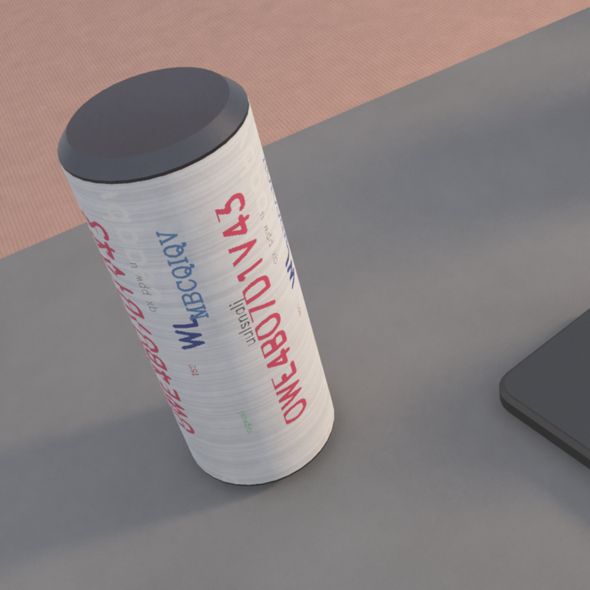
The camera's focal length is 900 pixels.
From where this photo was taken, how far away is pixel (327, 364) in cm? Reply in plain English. Approximately 34.4 centimetres.
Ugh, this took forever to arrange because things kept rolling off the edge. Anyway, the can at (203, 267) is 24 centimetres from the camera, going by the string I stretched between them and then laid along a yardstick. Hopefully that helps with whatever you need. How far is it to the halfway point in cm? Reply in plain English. That would be 12 centimetres.
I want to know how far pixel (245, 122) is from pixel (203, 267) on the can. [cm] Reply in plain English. Straight line: 4 centimetres.
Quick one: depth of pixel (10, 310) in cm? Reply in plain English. The depth is 40.9 centimetres.
